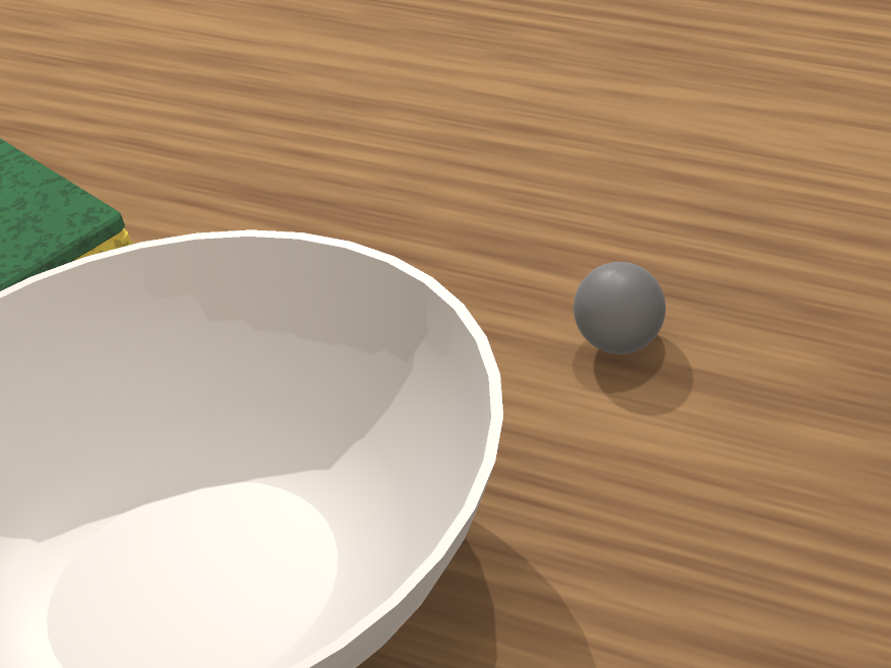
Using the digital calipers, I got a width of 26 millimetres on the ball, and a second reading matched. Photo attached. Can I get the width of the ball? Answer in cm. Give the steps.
Actual size = 2.6 cm (from the question)
Answer: 2.6 cm
